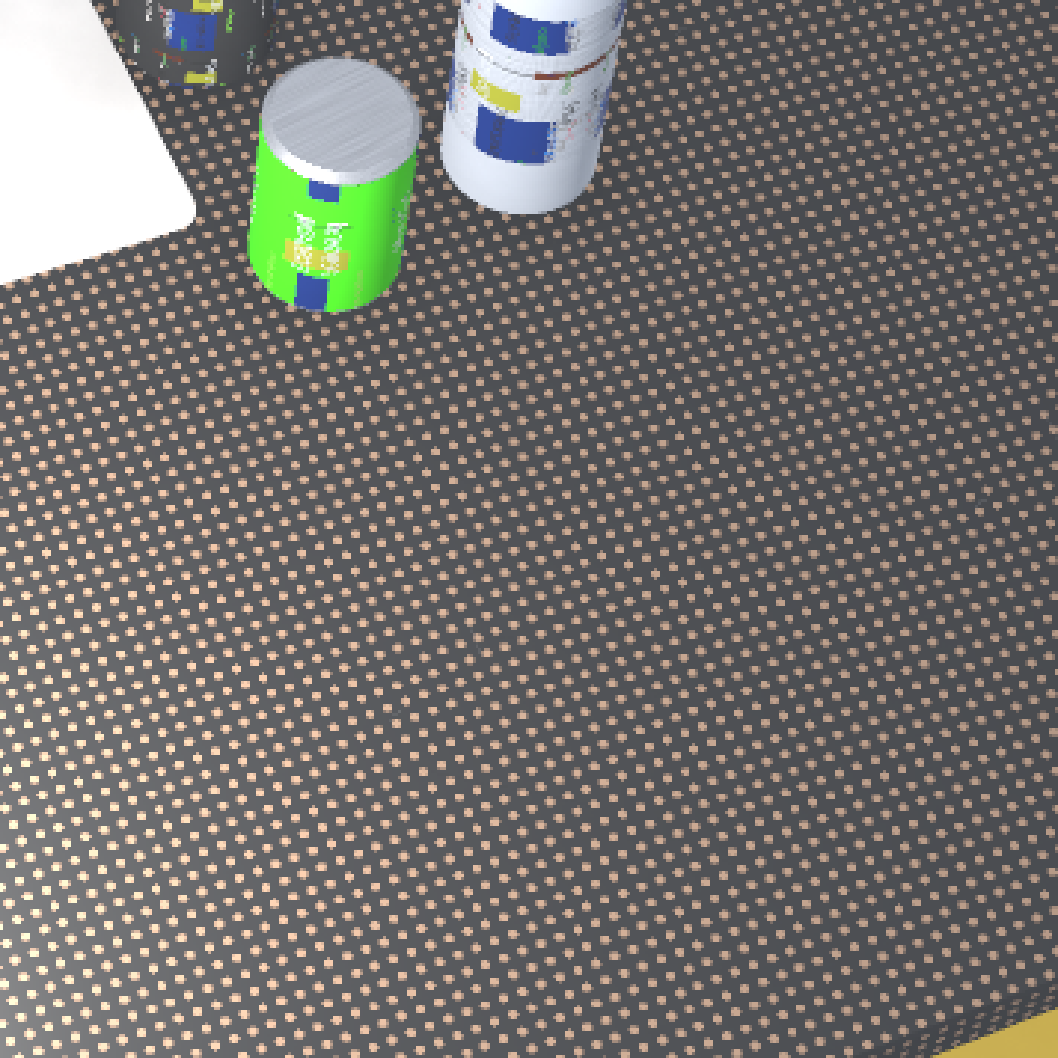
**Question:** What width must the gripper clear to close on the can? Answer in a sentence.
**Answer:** For the can, the width is 0.07 metres.

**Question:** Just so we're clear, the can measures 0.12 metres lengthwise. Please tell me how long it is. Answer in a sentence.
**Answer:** The longest visible dimension of the can is 0.12 metres.

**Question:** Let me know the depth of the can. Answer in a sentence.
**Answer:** The camera sees the can at a depth of 2.72 metres.

